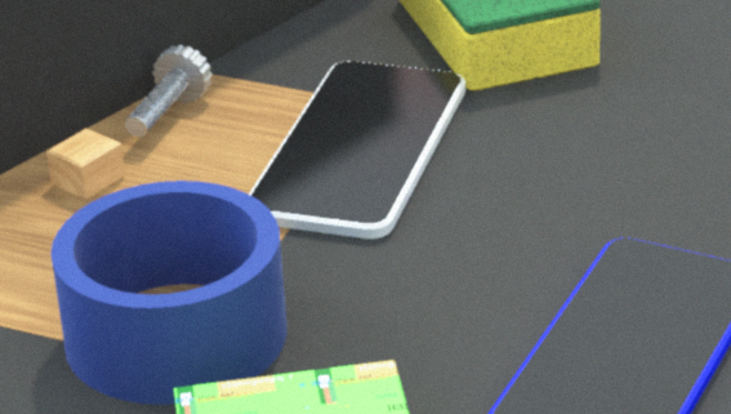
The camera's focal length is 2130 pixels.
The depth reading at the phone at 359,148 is 1010 millimeters.
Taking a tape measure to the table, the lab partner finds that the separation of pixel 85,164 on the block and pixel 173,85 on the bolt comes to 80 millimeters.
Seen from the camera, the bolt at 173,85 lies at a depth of 1044 millimeters.
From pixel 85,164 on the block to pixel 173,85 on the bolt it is 80 millimeters.
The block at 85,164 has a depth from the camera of 984 millimeters.
